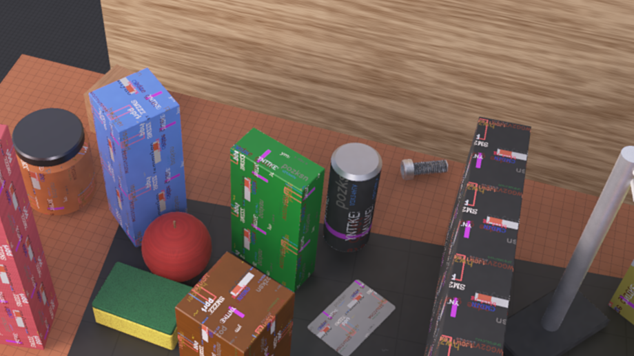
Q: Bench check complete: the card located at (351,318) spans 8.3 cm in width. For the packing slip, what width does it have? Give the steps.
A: Actual size = 8.3 cm, as given
There's nothing to calculate: the width is 8.3 cm.
